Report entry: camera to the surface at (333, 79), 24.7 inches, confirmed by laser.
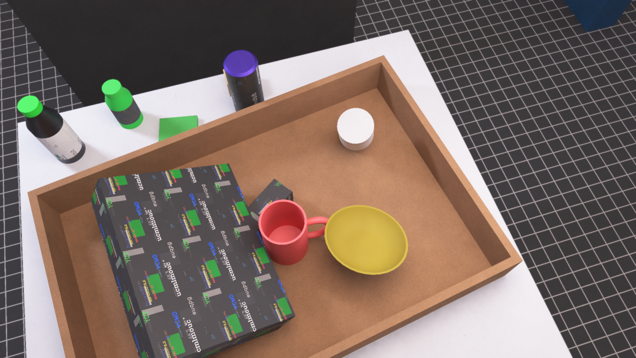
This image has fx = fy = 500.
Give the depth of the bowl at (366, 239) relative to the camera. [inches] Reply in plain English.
The camera is 21.7 inches from the bowl at (366, 239).

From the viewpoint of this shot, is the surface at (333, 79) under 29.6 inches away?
yes

